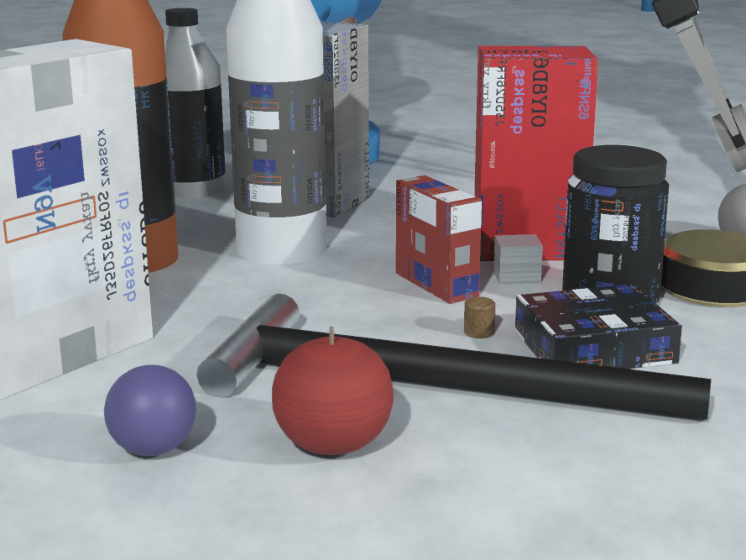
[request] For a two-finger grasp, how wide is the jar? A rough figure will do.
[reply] 7 centimeters.
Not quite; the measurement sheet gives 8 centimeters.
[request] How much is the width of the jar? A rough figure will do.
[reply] 8 centimeters.
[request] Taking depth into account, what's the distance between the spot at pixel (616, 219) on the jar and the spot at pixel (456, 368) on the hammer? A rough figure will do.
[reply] 20 centimeters.
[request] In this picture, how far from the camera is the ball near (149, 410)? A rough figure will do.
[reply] 70 centimeters.
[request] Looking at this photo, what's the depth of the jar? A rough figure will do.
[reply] 91 centimeters.
